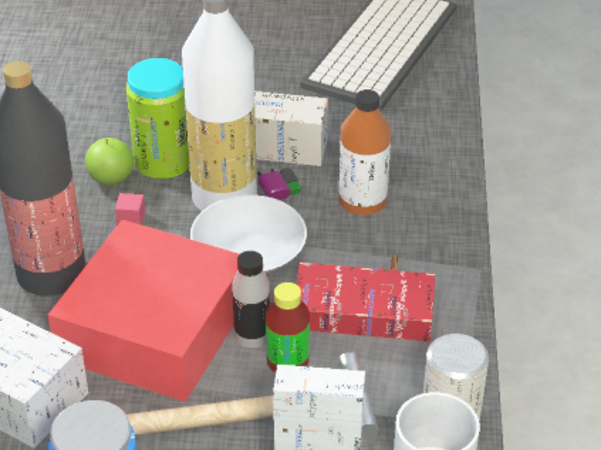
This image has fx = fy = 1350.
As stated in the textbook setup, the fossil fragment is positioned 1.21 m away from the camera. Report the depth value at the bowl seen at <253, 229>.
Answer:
It's 1.76 m away.
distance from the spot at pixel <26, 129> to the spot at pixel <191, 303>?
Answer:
roughly 0.27 m
